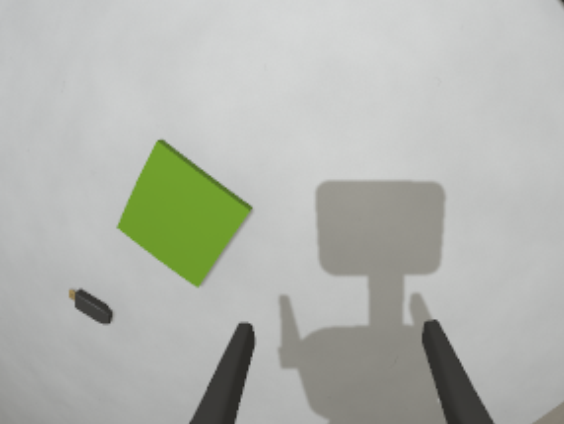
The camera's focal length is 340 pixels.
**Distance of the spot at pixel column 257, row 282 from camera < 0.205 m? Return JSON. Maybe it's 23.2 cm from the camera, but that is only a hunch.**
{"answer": true}

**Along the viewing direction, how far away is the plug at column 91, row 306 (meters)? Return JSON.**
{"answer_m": 0.198}

